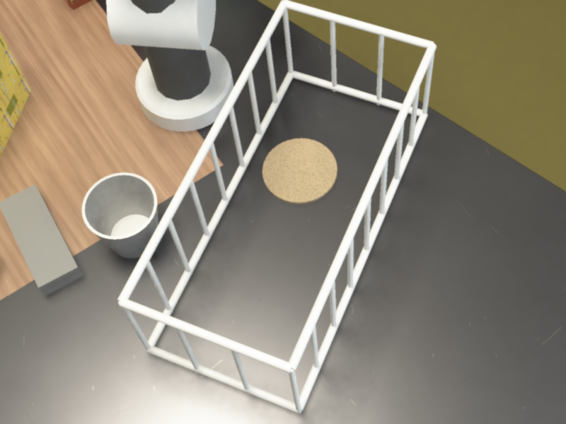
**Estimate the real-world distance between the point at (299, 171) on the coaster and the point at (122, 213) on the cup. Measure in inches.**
8.6 inches

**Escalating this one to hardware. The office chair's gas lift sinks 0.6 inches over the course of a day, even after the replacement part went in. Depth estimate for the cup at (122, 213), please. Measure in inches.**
42 inches

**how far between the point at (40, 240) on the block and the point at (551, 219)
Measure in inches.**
23.3 inches

